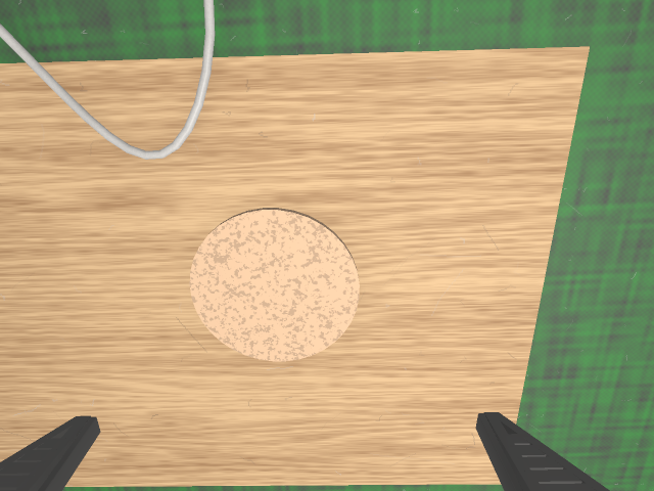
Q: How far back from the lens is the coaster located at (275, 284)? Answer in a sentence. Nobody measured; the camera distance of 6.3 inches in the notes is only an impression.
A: The camera sees the coaster located at (275, 284) at a depth of 8.8 inches.
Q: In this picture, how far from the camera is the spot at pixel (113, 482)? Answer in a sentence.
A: The spot at pixel (113, 482) is at a depth of 11.3 inches.
